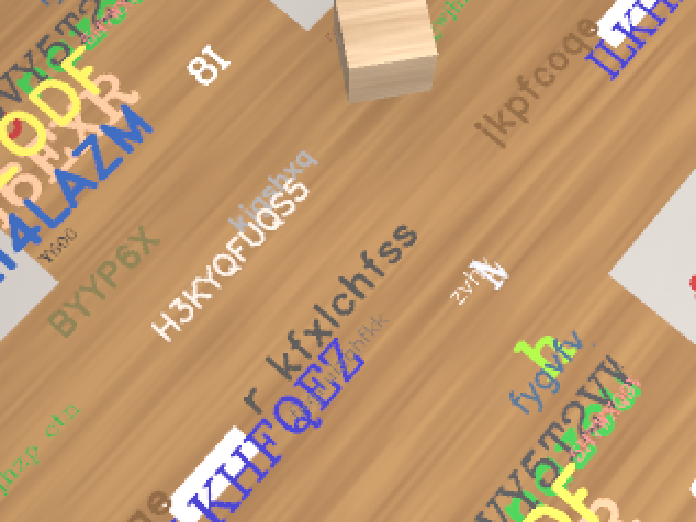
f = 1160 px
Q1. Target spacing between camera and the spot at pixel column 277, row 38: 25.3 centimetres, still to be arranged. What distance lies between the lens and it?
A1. The depth is 44.4 centimetres.

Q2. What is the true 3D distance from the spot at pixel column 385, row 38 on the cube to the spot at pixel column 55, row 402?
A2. 17.2 centimetres or so.

